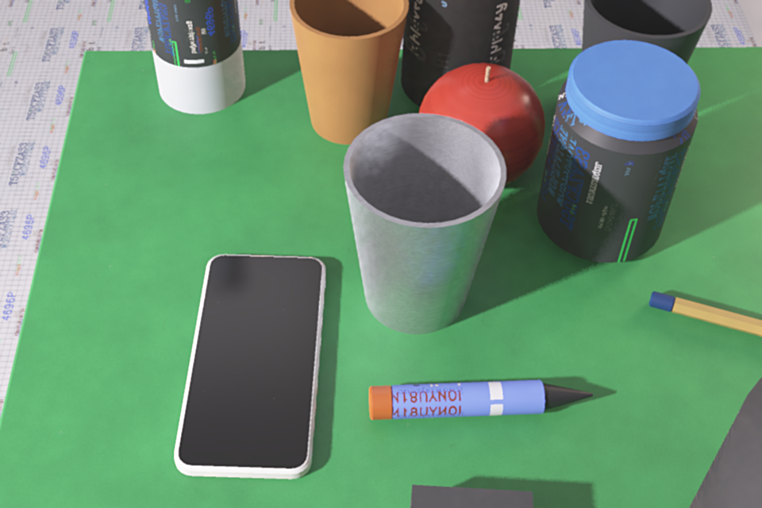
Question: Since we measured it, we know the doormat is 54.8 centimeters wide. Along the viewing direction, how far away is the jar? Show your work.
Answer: Actual size ~ 7.6 cm
Opposite edges: (551, 129), (680, 172)
Size in pixels = sqrt((680 - 551)**2 + (172 - 129)**2) = 136 px
Focal length ~ 1050 px
Depth = focal length * actual size / size in pixels = 1050 * 7.6 / 136 = 58.7 cm
